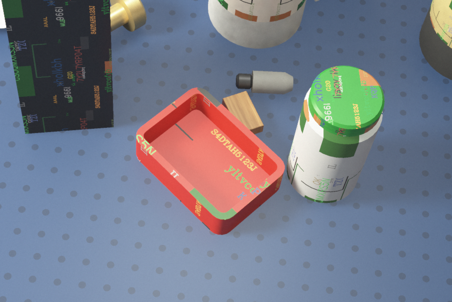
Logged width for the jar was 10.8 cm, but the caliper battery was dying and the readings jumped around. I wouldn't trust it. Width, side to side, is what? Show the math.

Depth ~ 78.6 cm
Opposite edges: (298, 122), (371, 146)
Apparent size = sqrt((371 - 298)**2 + (146 - 122)**2) = 77 px
Focal length ~ 1020 px
True size = depth * apparent size / focal length = 78.6 * 77 / 1020 = 5.9 cm
